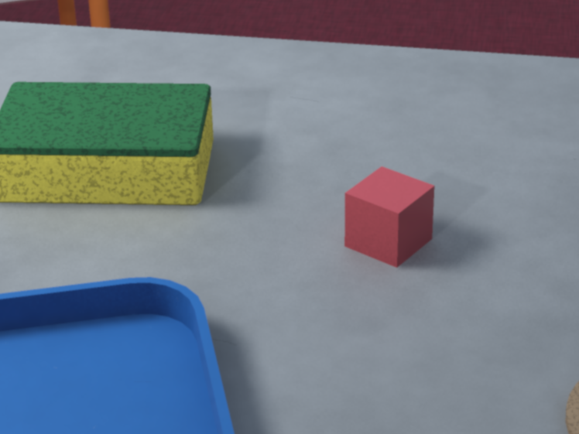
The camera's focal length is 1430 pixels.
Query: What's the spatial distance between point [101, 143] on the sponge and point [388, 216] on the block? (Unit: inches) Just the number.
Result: 6.4
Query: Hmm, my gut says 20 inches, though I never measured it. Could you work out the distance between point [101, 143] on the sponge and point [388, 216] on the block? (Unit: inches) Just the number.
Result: 6.4
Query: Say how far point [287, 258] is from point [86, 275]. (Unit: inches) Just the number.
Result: 4
